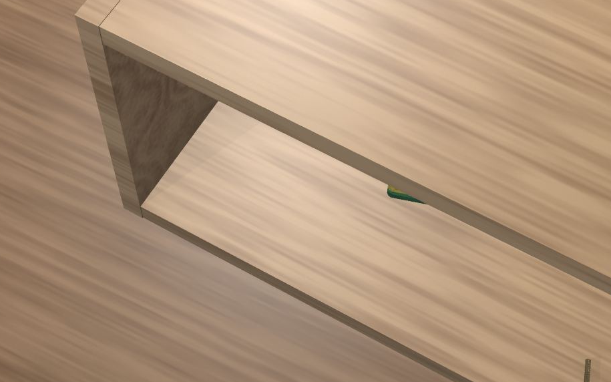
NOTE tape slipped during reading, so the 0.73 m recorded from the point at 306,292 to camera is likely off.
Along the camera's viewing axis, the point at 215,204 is 0.703 m out.
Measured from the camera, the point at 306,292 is 0.676 m away.
